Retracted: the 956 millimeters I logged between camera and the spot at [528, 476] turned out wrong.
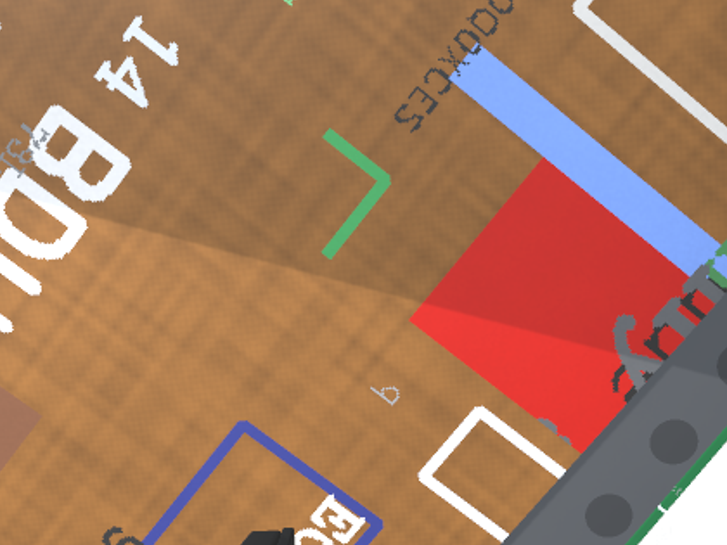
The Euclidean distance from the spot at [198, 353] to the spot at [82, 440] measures 27 millimeters.
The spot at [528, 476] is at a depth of 198 millimeters.
